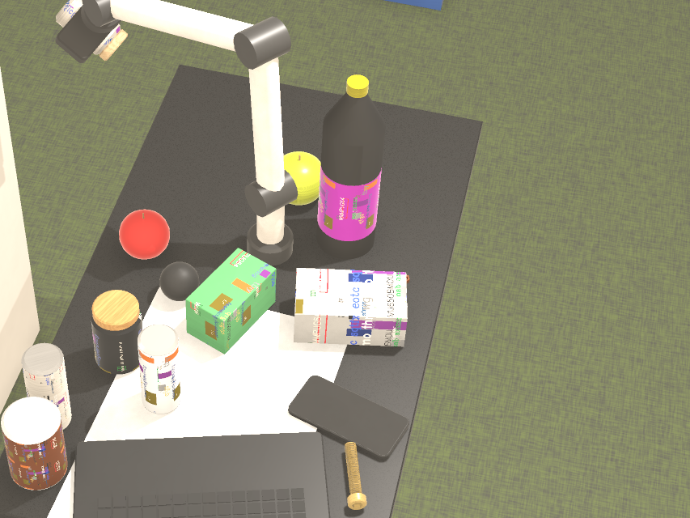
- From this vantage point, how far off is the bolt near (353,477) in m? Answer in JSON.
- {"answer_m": 1.96}
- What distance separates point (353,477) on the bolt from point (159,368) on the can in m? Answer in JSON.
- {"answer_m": 0.29}
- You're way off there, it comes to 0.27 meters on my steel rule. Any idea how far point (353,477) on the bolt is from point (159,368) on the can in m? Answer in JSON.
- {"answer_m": 0.27}
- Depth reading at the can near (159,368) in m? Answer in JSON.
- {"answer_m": 1.82}
